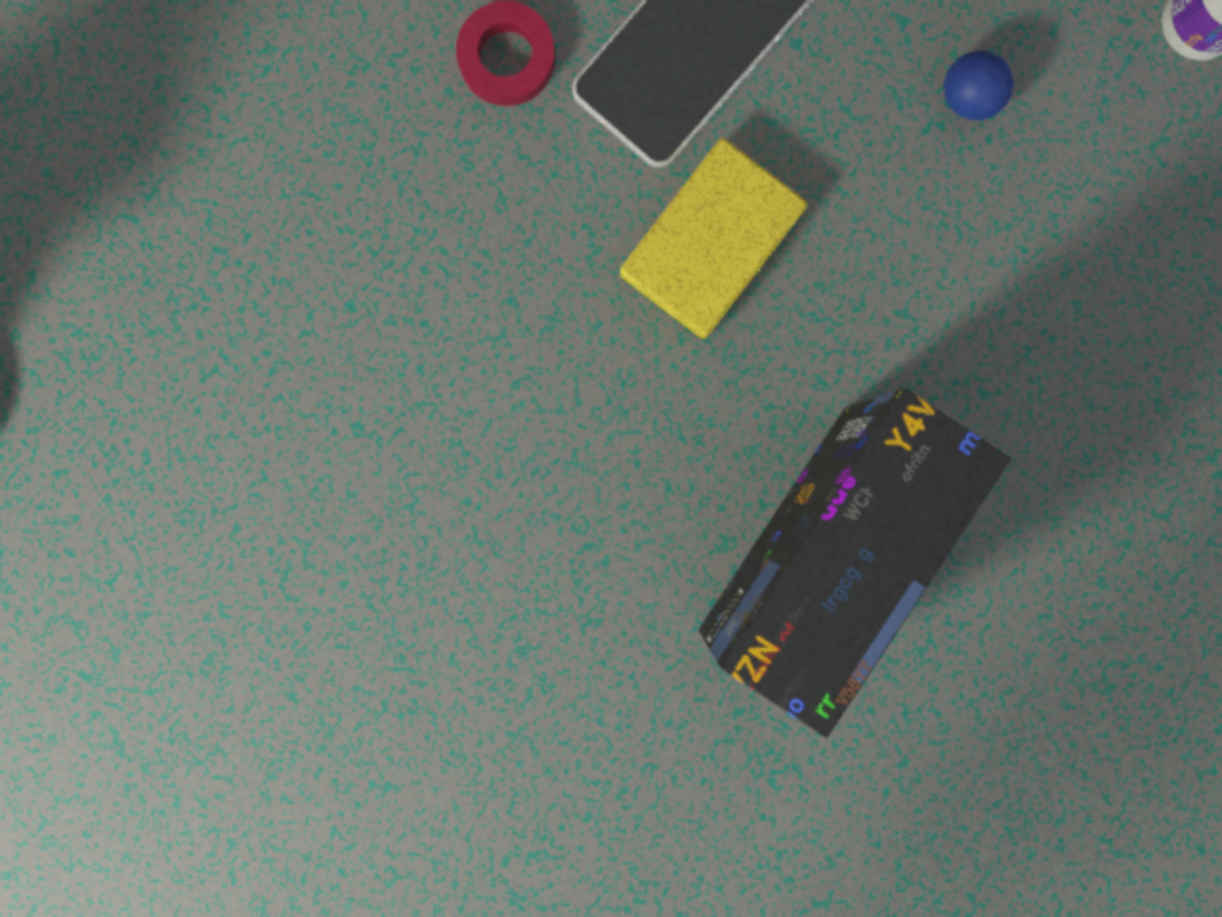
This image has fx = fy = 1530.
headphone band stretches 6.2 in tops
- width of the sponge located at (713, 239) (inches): 2.5
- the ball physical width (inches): 1.5
